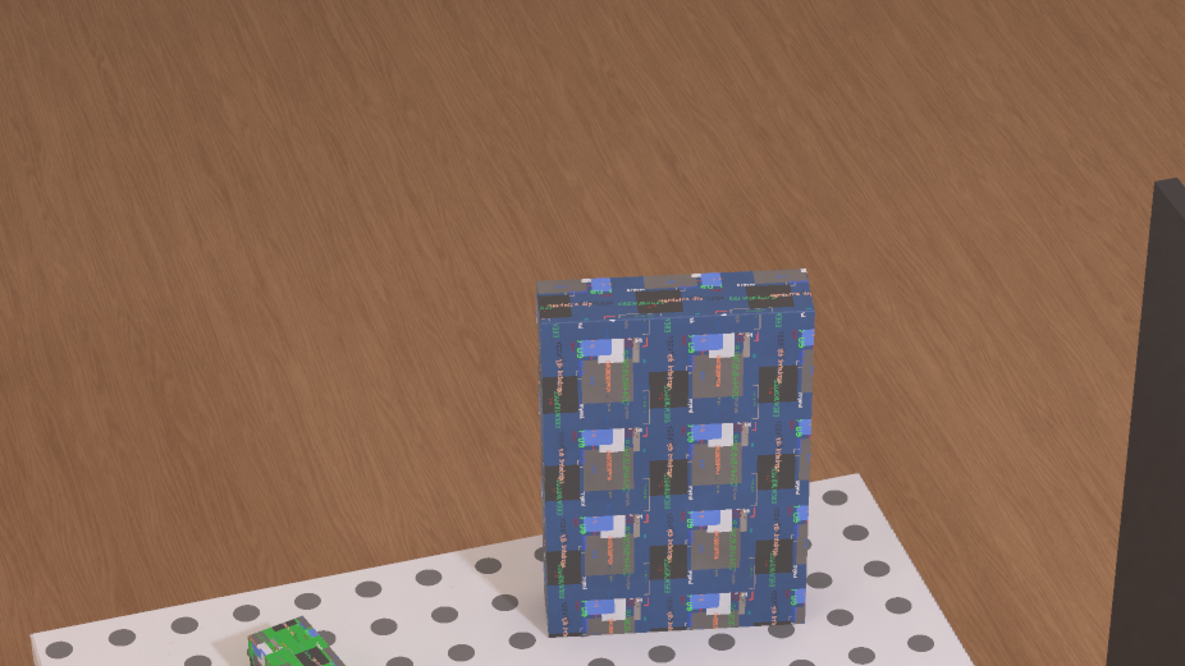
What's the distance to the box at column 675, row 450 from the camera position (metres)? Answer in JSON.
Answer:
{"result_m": 2.67}
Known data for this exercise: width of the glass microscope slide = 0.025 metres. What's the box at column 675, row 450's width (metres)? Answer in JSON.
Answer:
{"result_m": 0.2}
